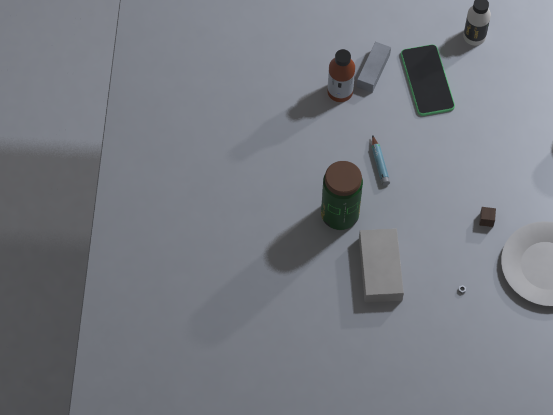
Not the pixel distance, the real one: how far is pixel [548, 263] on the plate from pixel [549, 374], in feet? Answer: 0.7ft
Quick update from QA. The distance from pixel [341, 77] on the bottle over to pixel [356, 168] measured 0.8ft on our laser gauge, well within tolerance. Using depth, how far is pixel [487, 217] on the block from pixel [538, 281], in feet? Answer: 0.5ft
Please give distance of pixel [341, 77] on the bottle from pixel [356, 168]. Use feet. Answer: 0.8ft
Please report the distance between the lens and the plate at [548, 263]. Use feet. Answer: 9.8ft
